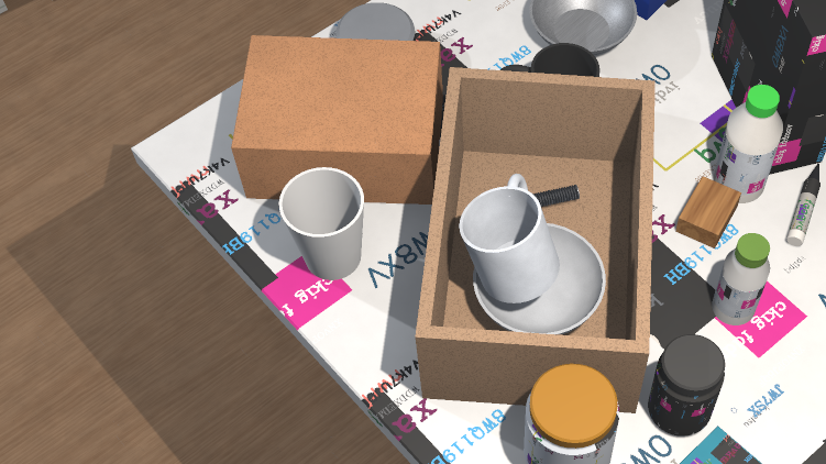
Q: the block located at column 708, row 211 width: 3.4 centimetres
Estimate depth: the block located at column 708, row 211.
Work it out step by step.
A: Real span ≈ 3.4 cm (given)
Endpoints: (688, 201), (728, 221)
Apparent span = sqrt((728 - 688)^2 + (221 - 201)^2) = 45 px
Focal length ≈ 1240 px
Depth = focal length * real span / apparent span = 1240 * 3.4 / 45 = 93.7 cm
